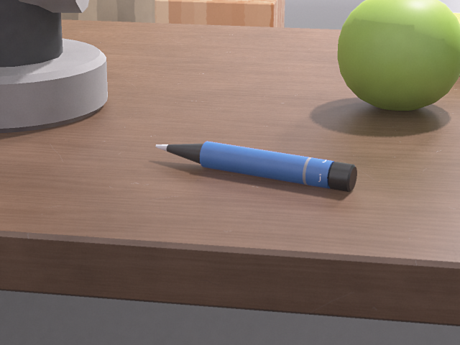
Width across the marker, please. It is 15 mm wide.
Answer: 15 mm
